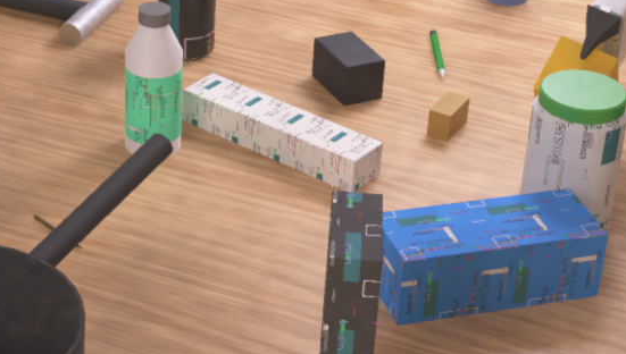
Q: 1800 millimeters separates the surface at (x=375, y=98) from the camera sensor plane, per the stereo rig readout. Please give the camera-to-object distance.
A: 1800 millimeters.
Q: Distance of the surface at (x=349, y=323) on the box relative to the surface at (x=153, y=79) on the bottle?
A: 473 millimeters.
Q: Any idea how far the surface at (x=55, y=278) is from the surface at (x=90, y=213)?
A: 74 millimeters.
